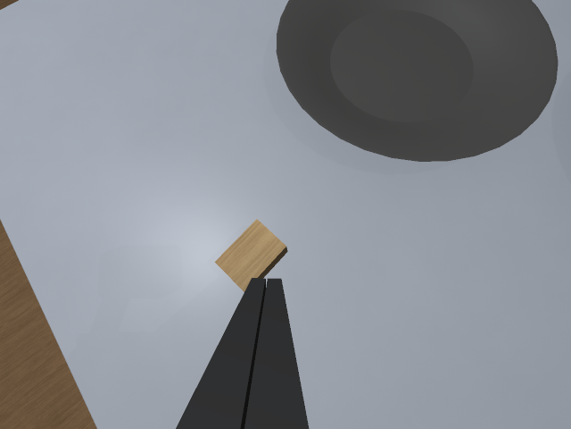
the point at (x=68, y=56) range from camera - 0.216 m
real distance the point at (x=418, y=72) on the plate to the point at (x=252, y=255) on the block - 0.189 m
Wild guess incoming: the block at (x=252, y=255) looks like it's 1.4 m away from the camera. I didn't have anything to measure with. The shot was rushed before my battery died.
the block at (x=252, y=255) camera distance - 0.139 m
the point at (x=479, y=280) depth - 0.155 m
